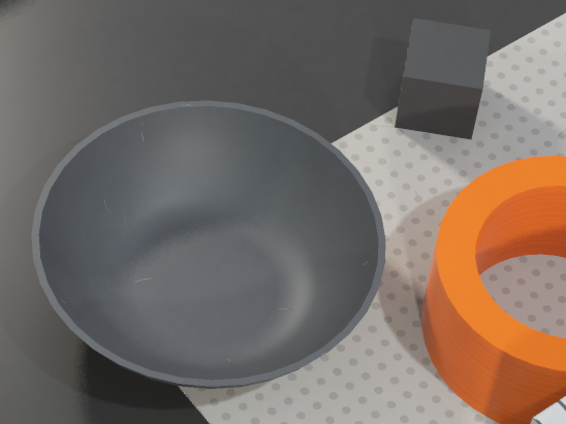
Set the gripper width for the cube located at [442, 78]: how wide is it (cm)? My estimate is 3.4 cm.
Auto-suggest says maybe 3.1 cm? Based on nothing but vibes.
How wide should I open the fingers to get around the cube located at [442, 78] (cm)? Something like 3.4 cm.
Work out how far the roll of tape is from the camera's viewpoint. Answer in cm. It's roughly 93 cm from the lens.
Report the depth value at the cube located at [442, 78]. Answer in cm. Roughly 95.4 cm from the viewpoint.
